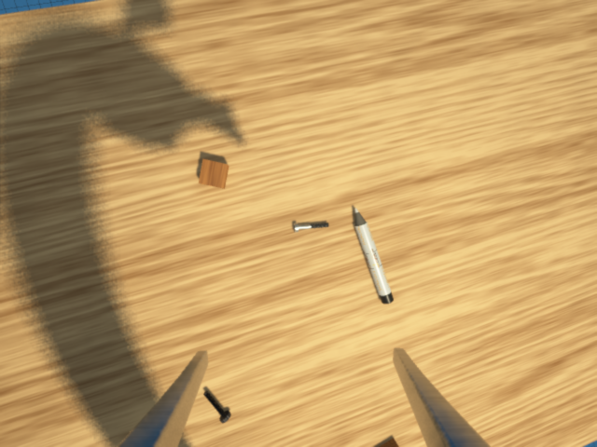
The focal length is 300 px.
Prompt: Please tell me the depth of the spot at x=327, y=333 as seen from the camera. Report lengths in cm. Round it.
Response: 40 cm

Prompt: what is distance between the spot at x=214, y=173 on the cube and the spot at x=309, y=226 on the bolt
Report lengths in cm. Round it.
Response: 13 cm

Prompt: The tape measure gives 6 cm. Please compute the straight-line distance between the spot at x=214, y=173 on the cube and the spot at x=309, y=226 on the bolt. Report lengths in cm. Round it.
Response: 6 cm

